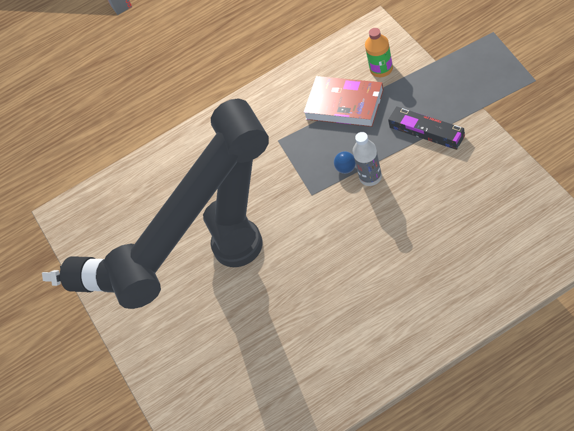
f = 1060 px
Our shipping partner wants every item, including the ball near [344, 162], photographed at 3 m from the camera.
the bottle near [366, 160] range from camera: 2.61 m
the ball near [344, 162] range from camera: 2.69 m
